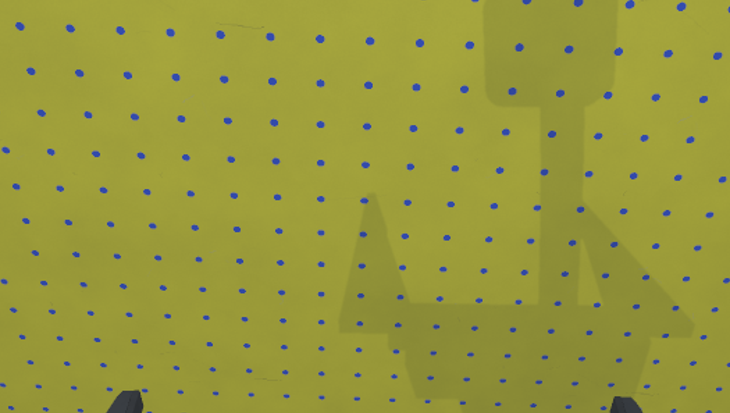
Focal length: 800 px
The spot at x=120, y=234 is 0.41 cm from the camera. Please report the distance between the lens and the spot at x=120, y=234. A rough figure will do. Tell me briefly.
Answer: About 0.41 meters, going by the photo. Is 0.41 cm a typo?
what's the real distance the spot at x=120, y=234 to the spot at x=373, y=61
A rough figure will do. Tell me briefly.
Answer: Approximately 0.16 meters.
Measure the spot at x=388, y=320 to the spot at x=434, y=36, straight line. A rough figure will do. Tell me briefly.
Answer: It's about 0.17 meters.
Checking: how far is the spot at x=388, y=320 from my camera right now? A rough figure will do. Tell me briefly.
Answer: I'd say 0.45 meters.
